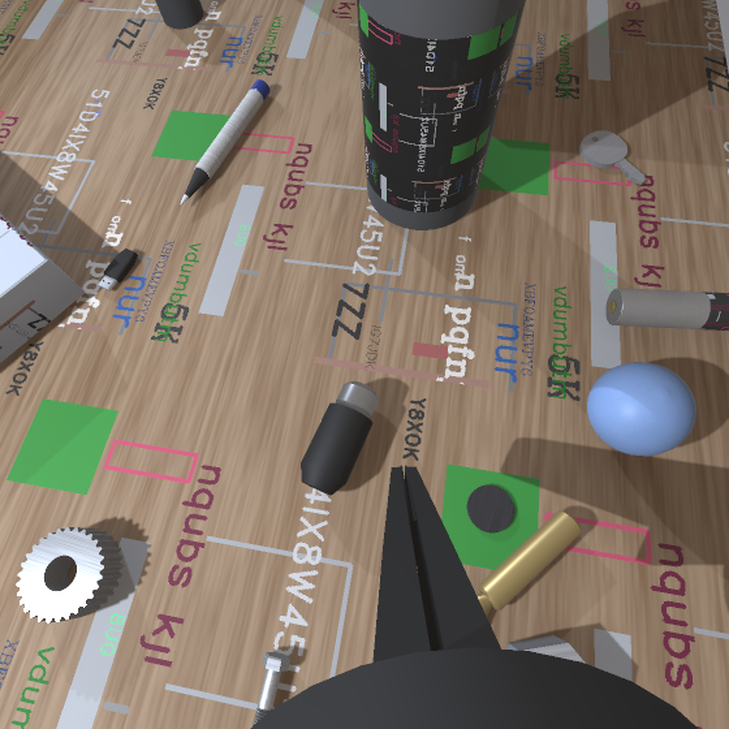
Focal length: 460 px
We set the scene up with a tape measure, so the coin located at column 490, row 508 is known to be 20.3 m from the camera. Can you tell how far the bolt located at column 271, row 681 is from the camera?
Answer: 17.8 cm
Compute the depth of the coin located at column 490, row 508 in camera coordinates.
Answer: It looks closer to 20.3 cm, so I'd double-check that 20.3 m.
